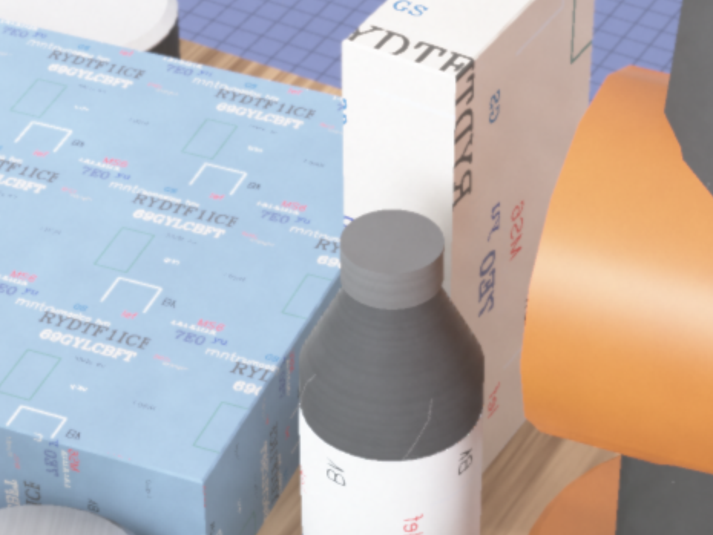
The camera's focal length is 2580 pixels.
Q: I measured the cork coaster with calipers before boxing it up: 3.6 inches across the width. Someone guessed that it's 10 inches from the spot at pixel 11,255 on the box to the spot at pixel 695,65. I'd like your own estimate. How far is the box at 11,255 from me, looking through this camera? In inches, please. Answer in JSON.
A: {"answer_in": 35}
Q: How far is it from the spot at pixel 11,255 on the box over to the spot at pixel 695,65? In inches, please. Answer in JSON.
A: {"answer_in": 12}
